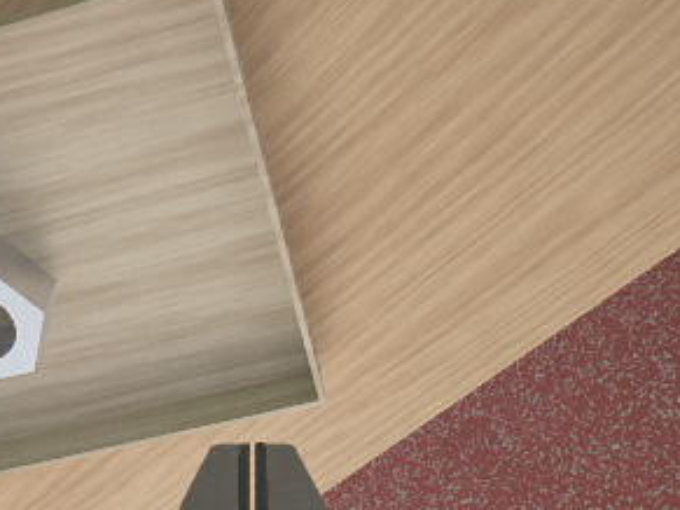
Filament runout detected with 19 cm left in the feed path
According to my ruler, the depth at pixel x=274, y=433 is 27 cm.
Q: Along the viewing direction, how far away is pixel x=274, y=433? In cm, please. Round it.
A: 27 cm
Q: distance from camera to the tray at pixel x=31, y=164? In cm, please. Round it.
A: 21 cm
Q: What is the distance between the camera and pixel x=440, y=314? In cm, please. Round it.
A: 26 cm
